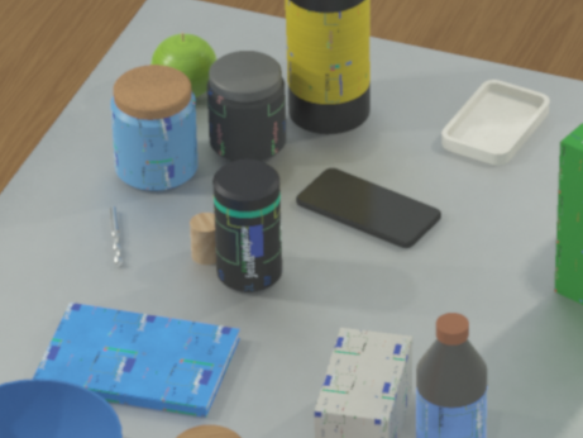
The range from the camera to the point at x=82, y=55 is 4.68 m.
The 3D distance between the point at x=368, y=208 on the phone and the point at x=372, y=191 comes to 0.03 m.
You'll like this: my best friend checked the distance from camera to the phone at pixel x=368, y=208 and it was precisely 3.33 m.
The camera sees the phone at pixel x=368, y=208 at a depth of 3.33 m.
